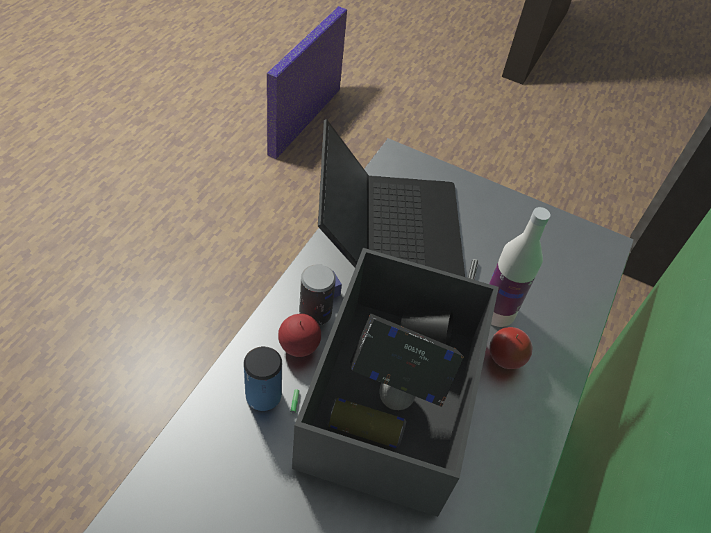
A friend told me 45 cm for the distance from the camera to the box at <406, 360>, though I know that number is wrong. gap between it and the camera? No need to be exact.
about 115 cm
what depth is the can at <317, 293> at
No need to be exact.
about 127 cm
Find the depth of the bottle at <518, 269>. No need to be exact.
about 126 cm
